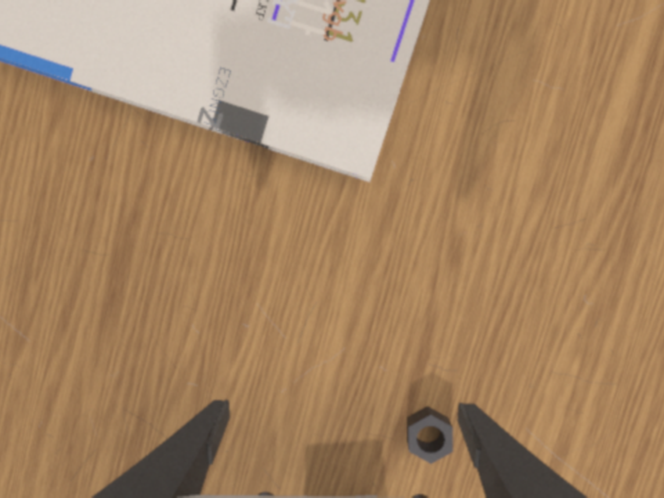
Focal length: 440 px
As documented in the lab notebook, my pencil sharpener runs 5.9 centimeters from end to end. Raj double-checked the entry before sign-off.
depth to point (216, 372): 20.9 centimeters.
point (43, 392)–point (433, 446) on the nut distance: 18.6 centimeters.
